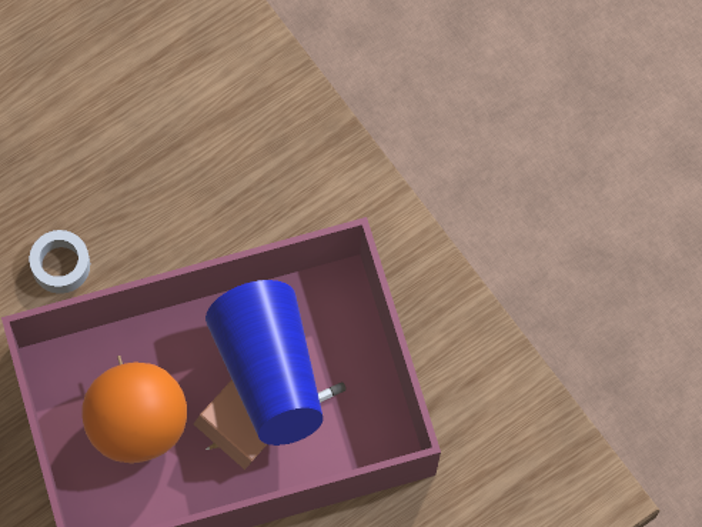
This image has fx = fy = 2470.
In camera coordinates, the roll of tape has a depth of 2.03 meters.
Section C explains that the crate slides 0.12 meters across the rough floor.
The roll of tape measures 0.05 meters across.
